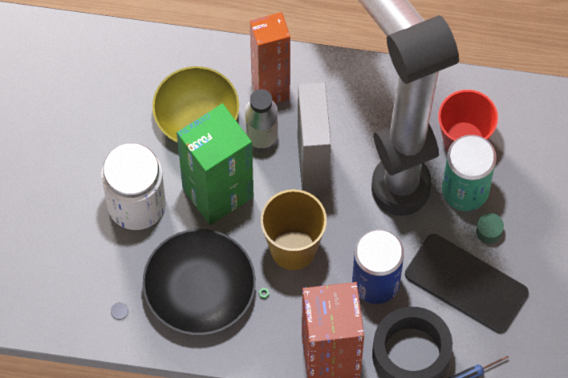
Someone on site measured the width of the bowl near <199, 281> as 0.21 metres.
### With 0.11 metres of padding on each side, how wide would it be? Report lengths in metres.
0.43

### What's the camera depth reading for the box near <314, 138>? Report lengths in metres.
4.29

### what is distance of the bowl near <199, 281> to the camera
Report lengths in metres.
4.46

